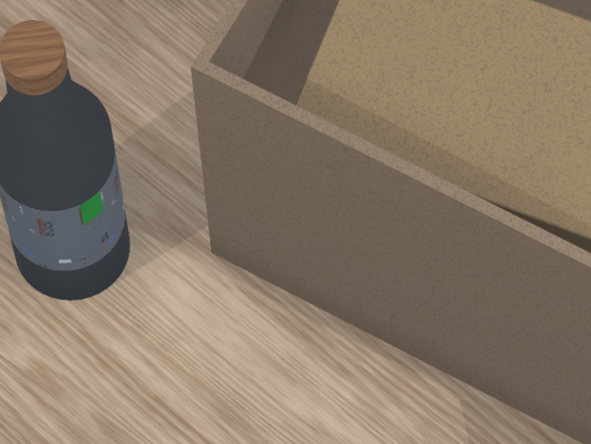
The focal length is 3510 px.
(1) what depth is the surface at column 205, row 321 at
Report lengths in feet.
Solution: 5.9 feet.
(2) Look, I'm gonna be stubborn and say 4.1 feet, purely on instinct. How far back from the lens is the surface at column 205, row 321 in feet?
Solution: 5.9 feet.
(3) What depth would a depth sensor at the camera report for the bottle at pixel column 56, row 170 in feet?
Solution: 5.5 feet.
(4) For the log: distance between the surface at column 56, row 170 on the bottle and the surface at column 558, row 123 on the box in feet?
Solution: 0.8 feet.
